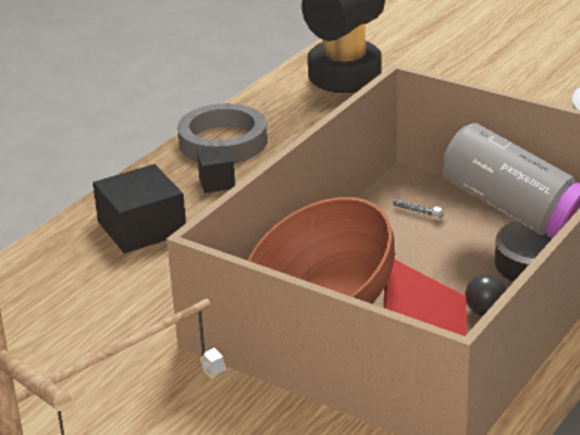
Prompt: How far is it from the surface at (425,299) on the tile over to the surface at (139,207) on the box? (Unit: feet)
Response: 1.1

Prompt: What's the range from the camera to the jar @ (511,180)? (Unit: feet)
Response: 4.4

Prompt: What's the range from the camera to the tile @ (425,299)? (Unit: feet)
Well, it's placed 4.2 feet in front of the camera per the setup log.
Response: 4.2

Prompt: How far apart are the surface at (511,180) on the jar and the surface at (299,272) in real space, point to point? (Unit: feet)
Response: 0.7

